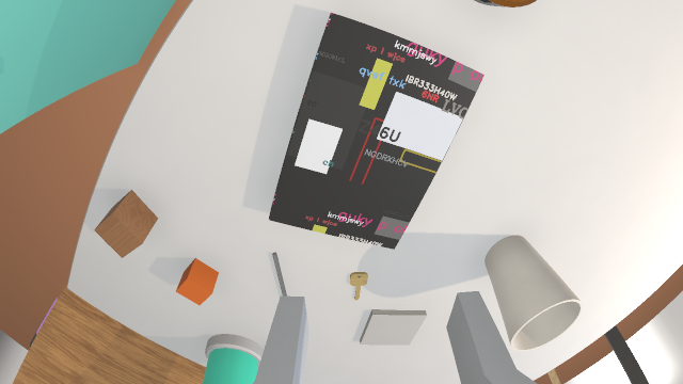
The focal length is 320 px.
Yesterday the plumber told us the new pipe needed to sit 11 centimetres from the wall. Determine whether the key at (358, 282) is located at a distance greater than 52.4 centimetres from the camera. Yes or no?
no
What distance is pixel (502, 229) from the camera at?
32.8 centimetres
